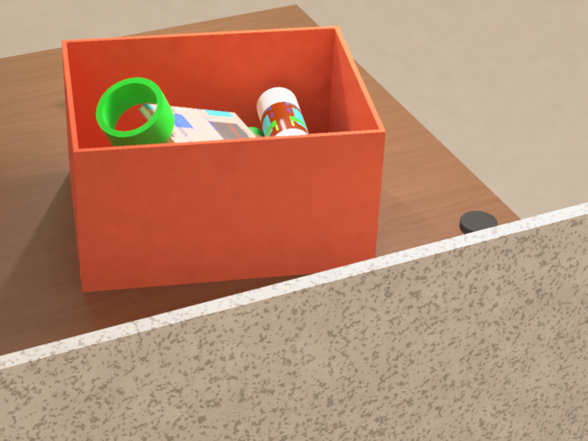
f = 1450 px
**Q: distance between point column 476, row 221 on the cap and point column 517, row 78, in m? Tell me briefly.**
About 2.38 m apart.

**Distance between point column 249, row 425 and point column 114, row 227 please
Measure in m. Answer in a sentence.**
The distance is about 0.35 m.

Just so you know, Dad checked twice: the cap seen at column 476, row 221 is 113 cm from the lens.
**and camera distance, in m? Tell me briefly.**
From what you told me, 1.13 m.

